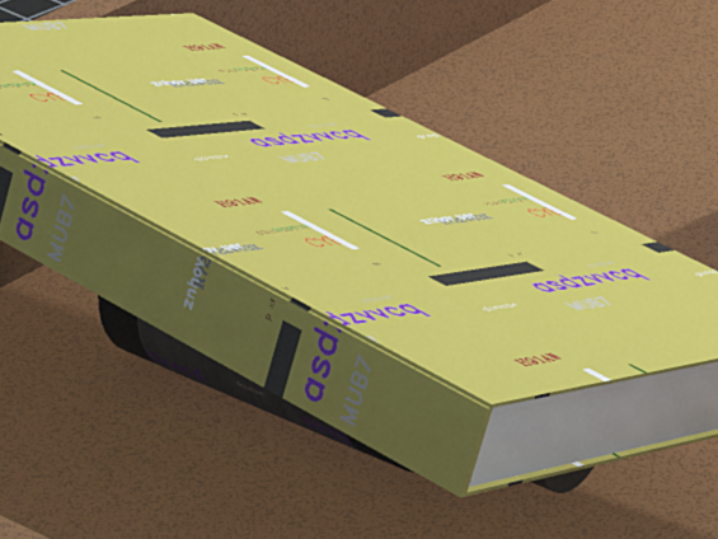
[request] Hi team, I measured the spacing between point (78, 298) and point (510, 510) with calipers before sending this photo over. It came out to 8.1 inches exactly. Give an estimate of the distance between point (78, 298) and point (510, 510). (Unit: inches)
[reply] 8.1 inches, going by the figure you gave.
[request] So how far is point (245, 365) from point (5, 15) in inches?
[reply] Straight line: 19.8 inches.
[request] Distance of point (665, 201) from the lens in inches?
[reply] Depth: 53.5 inches.
